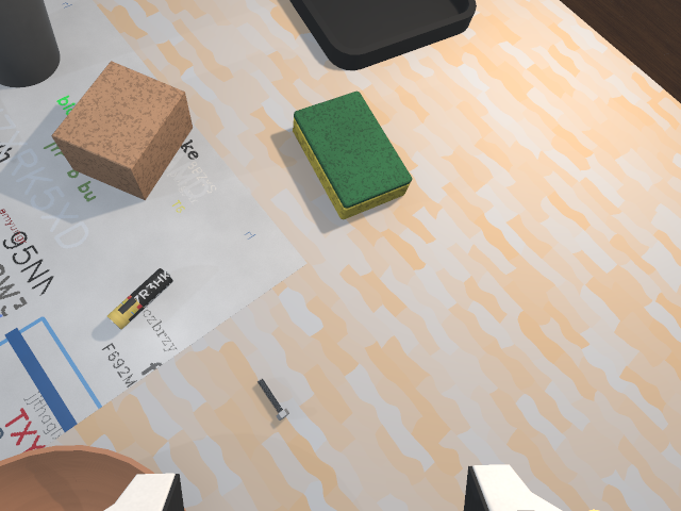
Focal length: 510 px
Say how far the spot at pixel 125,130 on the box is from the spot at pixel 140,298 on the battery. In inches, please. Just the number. 4.9
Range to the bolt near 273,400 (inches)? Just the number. 14.3
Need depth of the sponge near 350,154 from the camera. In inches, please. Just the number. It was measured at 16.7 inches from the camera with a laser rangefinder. 16.7
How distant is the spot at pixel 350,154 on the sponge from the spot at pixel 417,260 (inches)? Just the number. 4.1
